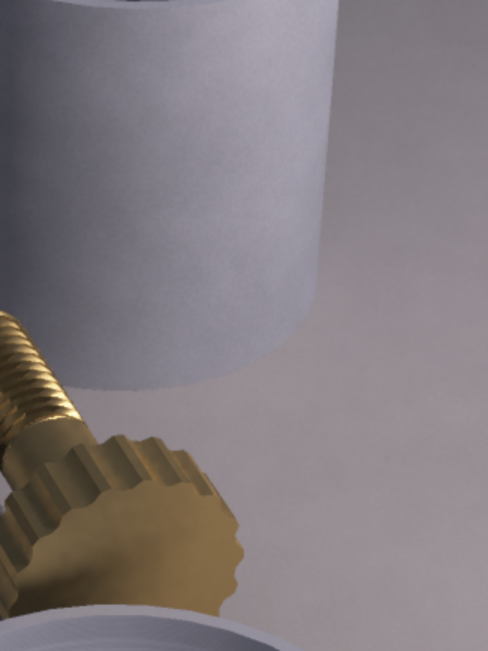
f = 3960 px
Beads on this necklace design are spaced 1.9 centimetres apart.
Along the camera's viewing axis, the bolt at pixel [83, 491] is 74.1 centimetres out.
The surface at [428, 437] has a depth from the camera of 83.7 centimetres.
